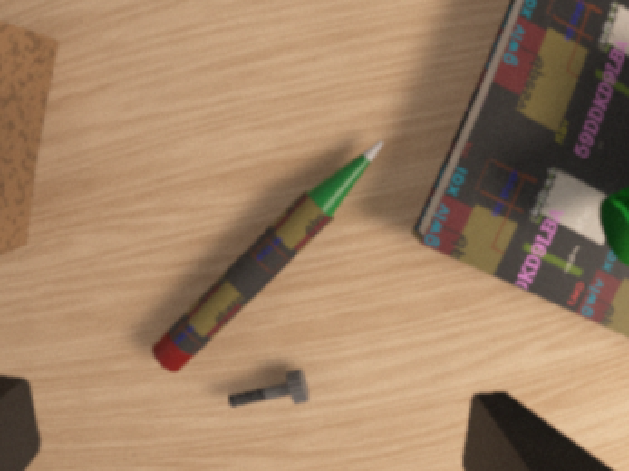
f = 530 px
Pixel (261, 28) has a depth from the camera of 19.8 cm.
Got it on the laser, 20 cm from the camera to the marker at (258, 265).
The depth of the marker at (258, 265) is 20 cm.
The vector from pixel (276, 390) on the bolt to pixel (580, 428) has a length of 15.1 cm.
